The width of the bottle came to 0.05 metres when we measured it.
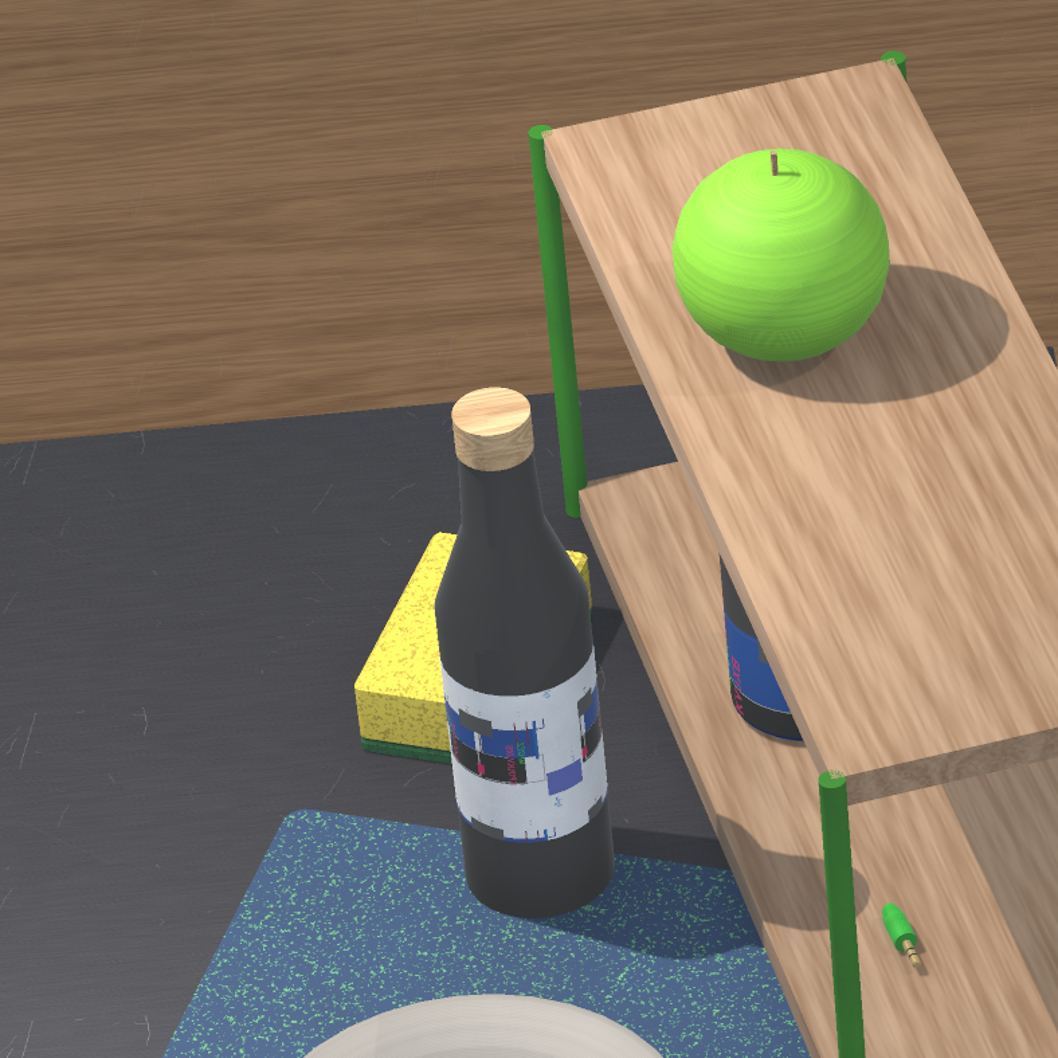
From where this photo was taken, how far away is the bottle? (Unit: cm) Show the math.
Actual size ~ 5.0 cm (from the question)
Edge pixels: (441, 660), (592, 644)
Size in pixels = sqrt((592 - 441)**2 + (660 - 644)**2) = 152 px
Focal length ~ 7080 px
Depth = focal length * actual size / size in pixels = 7080 * 5.0 / 152 = 232.9 cm
